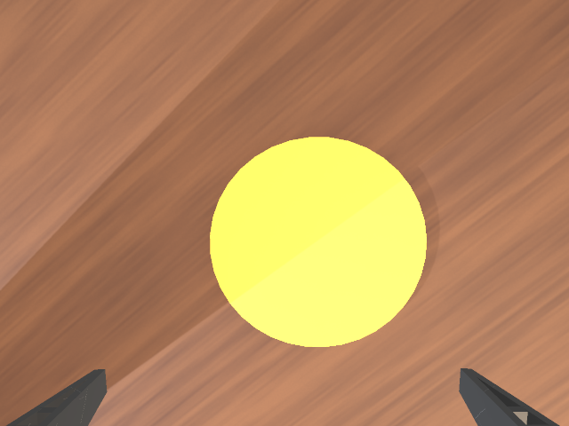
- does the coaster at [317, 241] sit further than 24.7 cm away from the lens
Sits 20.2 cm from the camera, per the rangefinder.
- no
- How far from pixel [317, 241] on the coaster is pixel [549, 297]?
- I get 11.3 cm.
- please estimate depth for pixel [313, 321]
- 20.9 cm from the camera.
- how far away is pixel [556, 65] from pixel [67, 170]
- 22.5 cm
